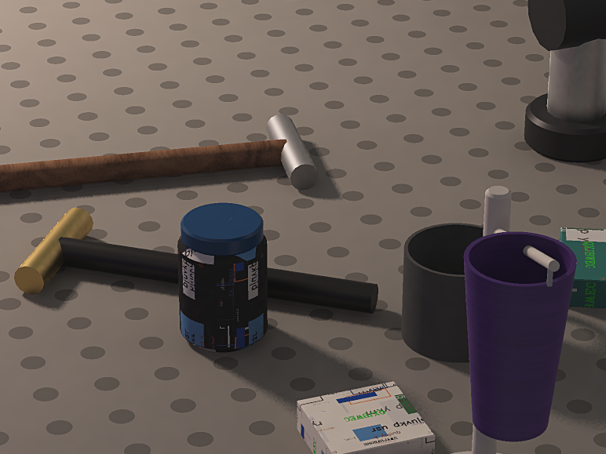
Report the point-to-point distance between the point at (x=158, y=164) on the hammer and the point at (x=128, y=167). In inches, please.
1.1
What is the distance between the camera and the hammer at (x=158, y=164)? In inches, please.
74.7
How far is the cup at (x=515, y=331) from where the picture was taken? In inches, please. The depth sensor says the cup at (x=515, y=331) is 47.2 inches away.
47.2
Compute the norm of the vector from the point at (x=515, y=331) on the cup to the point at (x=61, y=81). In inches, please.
39.3
